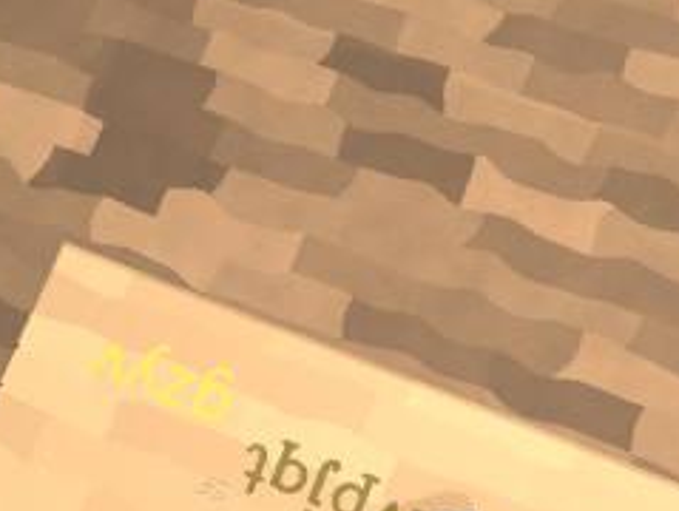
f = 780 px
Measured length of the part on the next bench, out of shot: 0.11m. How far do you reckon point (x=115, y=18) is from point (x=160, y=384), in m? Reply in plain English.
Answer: Roughly 1.001m in a straight line.
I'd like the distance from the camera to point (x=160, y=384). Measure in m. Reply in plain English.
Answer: It's 0.266m away.
